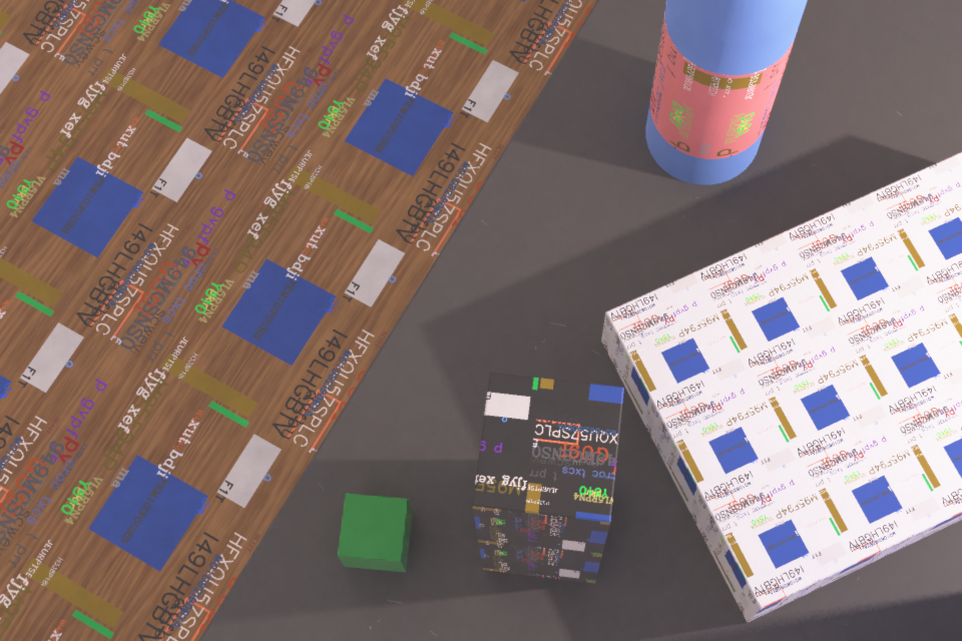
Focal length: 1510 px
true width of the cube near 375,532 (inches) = 1.6
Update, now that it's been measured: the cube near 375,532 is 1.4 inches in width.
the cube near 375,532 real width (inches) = 1.4
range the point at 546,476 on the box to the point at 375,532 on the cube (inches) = 6.2
